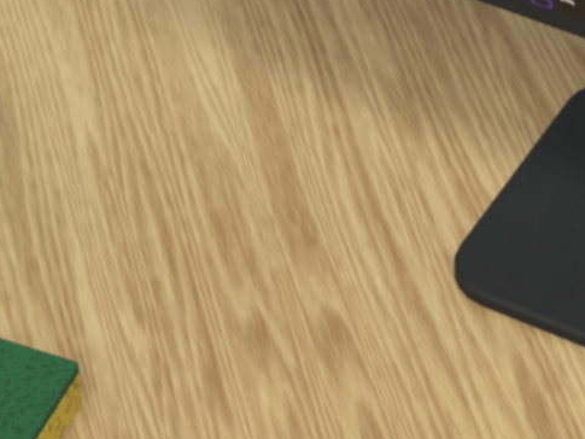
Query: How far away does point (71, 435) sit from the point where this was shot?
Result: 1.32 m
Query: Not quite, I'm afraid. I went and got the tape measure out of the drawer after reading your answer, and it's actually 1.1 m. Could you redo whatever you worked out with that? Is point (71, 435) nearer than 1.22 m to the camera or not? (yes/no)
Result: Yes
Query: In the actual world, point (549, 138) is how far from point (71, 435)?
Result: 0.25 m
